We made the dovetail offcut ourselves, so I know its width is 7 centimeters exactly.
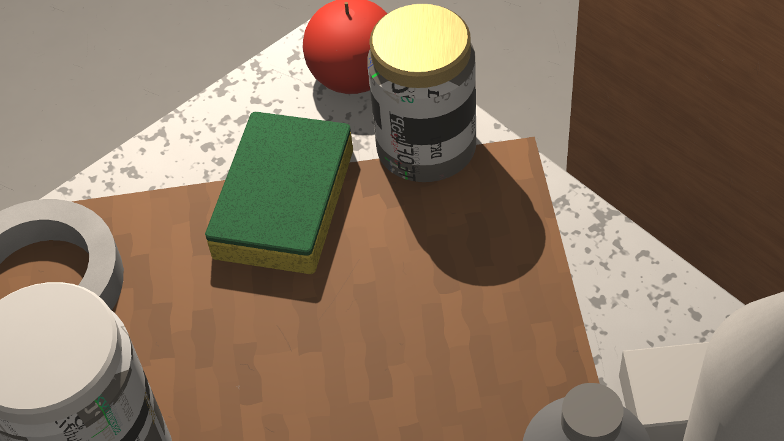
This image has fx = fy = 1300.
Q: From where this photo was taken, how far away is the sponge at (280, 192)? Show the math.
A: Physical span ~ 7.8 cm
Edges: (227, 174), (334, 208)
Span in pixels = sqrt((334 - 227)**2 + (208 - 174)**2) = 112 px
Distance = focal length * physical span / span in pixels = 1300 * 7.8 / 112 = 90.5 cm
